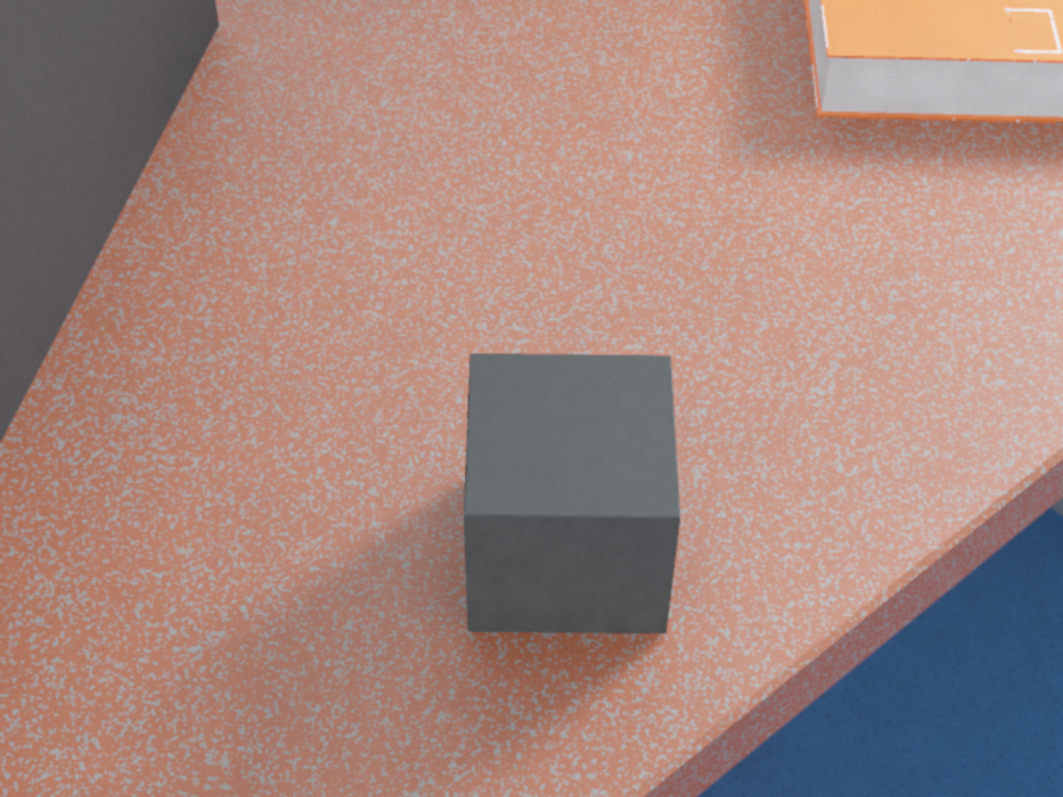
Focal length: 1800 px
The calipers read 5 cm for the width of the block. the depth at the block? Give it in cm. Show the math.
Actual size = 5.0 cm (your figure)
Edges: (464, 493), (678, 493)
Size in the image = 678 - 464 = 214 px
Depth = focal length * actual size / size in the image = 1800 * 5.0 / 214 = 42.1 cm
